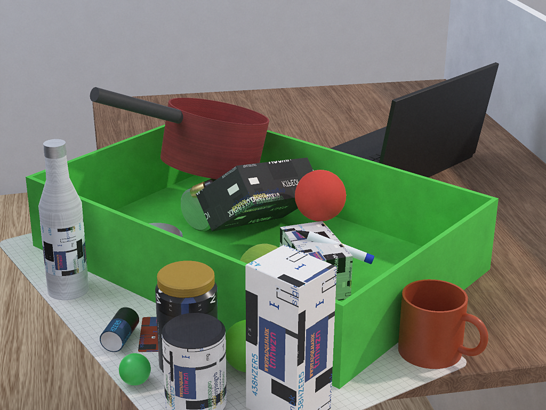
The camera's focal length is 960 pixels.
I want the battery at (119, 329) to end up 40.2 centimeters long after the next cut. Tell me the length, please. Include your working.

Distance from the camera ≈ 127.9 cm
Endpoints: (106, 349), (132, 309)
Apparent size = √((132 − 106)² + (349 − 309)²) = 48 px
True size = distance from the camera × apparent size / focal length = 127.9 × 48 / 960 = 6.4 cm
